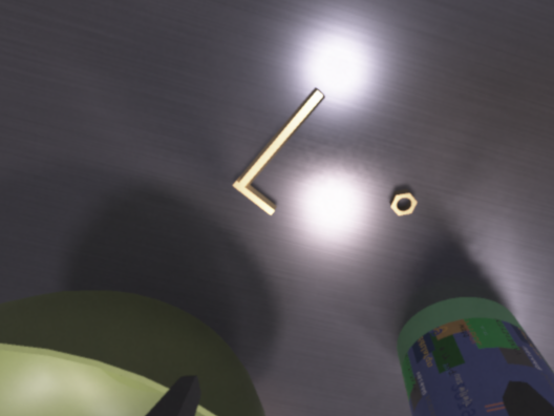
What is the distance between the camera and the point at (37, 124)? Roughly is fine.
~15 centimeters
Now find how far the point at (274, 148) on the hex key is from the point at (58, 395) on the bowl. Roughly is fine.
~20 centimeters
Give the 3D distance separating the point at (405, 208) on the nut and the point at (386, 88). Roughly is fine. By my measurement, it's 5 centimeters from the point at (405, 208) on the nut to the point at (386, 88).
5 centimeters
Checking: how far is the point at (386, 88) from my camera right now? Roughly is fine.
~12 centimeters
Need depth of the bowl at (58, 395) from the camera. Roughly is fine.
~20 centimeters
